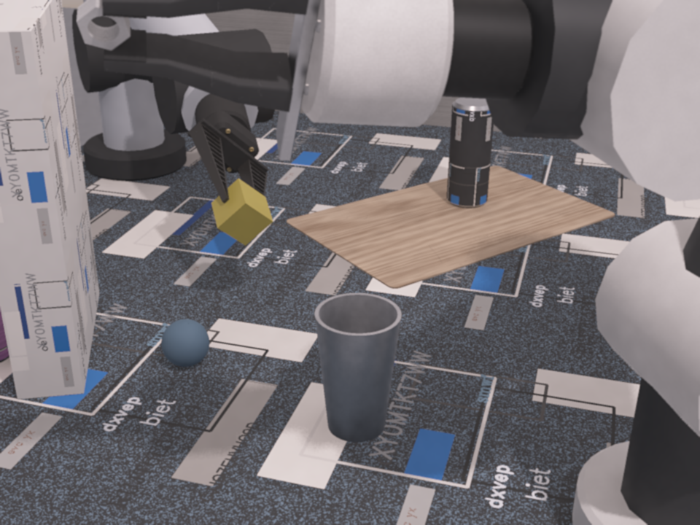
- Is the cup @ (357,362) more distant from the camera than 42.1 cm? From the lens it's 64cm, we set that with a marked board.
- Yes.
